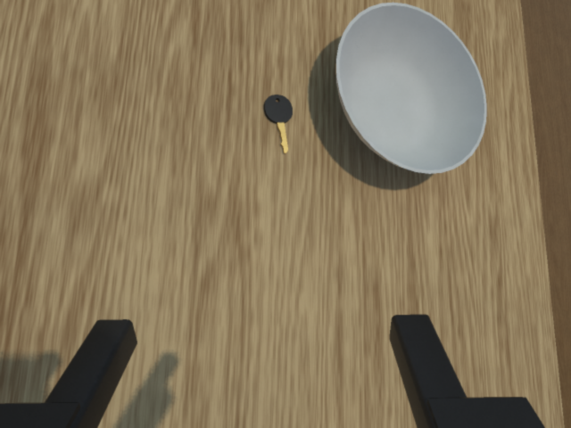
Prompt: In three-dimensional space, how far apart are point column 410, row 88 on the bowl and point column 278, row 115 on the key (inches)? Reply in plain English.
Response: Looks like 6.1 in.

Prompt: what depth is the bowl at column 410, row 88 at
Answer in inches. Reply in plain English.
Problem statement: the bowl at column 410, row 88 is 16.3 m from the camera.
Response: That 16.3 m doesn't fit this picture. I'd estimate 16.3 in.

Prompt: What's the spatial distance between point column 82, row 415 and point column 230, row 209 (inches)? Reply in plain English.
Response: 9.7 in

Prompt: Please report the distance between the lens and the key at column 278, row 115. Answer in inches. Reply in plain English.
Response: About 14 in.

